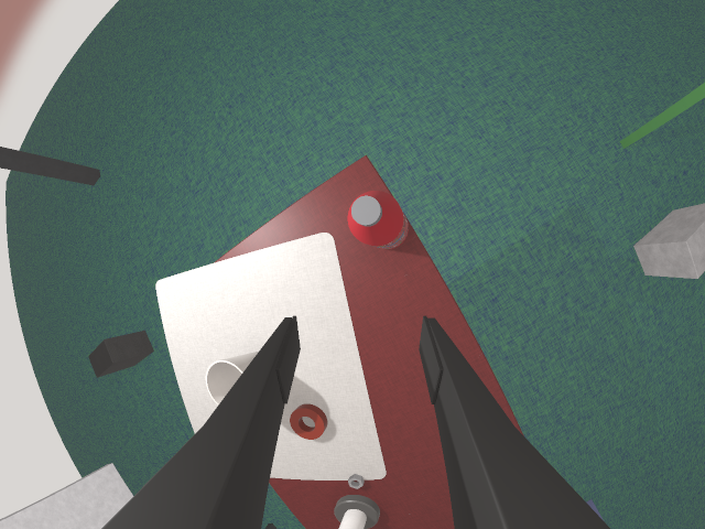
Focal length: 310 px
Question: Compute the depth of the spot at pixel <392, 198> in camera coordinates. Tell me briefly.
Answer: The spot at pixel <392, 198> sits about 0.354 m away.

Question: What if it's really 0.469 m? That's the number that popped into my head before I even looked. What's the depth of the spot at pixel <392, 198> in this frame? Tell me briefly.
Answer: The spot at pixel <392, 198> sits about 0.354 m away.

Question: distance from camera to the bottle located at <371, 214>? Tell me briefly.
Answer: It's about 0.31 m away.

